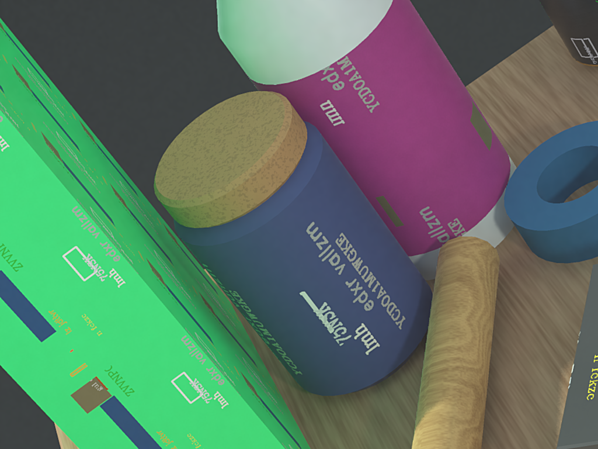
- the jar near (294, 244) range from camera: 65.2 centimeters
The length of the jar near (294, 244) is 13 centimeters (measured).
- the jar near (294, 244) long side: 13 centimeters
